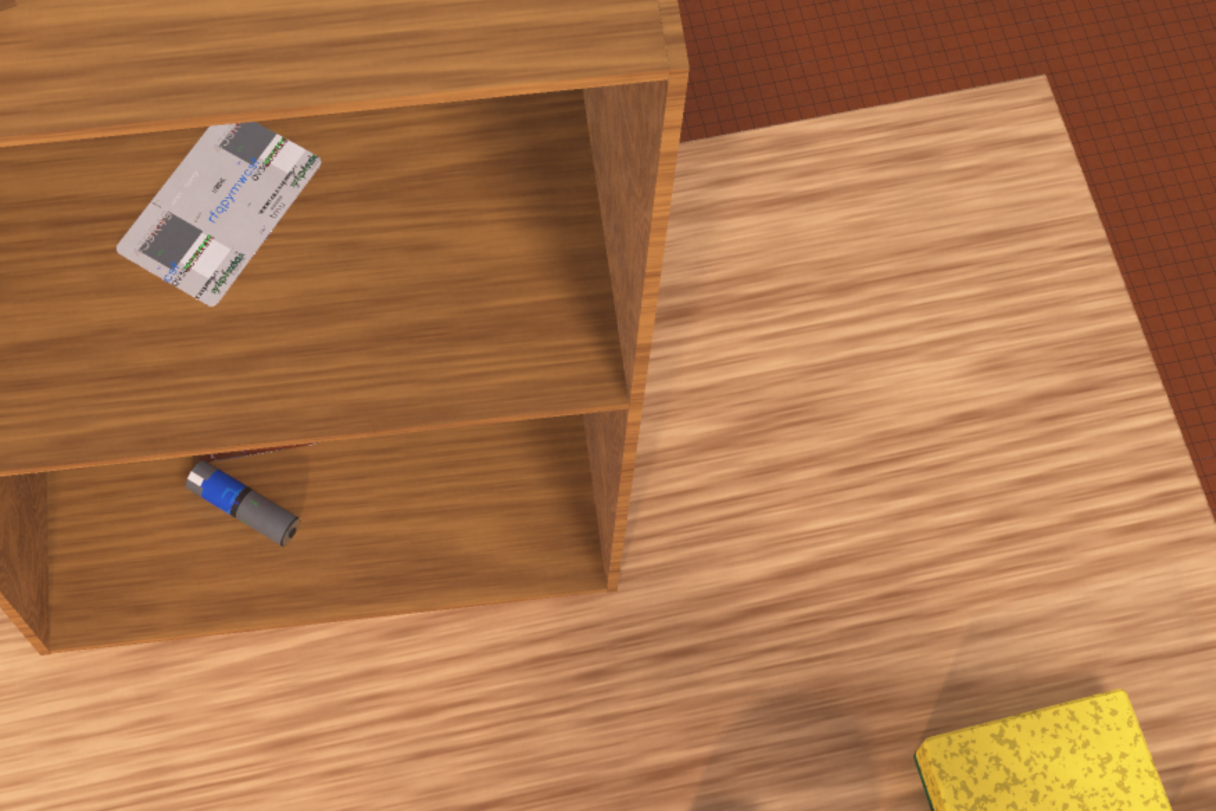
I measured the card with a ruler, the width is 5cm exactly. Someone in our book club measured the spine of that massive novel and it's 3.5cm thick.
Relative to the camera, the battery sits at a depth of 102.7cm.
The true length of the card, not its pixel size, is 7.9cm.
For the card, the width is 5cm.
